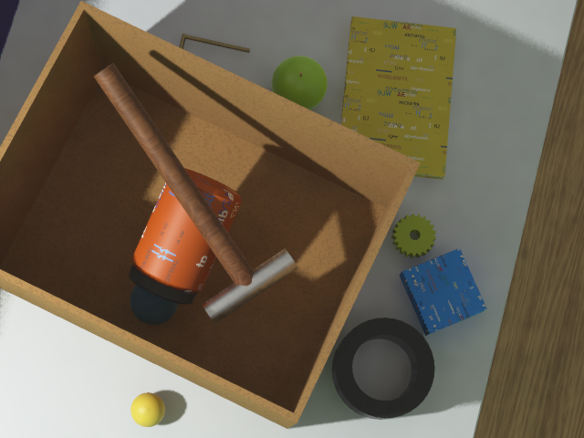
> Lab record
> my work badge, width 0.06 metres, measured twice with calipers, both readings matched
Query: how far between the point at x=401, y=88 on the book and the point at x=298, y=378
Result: 0.38 metres
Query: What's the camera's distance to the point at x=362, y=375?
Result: 1.47 metres
